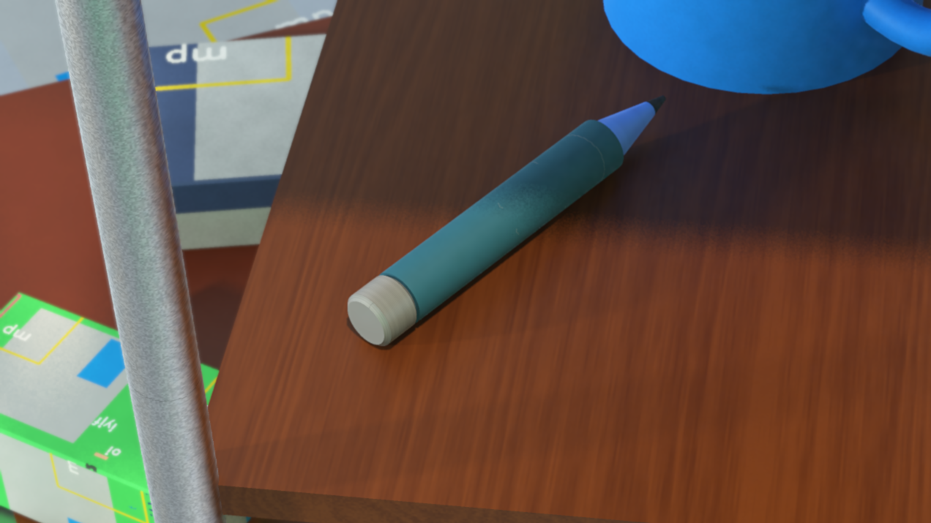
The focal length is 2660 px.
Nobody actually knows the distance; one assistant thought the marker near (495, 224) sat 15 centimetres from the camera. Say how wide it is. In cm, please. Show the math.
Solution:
Distance ~ 55.5 cm
Endpoints: (492, 190), (528, 236)
Size in the image = sqrt((528 - 492)**2 + (236 - 190)**2) = 58 px
Physical size = distance * size in the image / focal length = 55.5 * 58 / 2660 = 1.2 cm
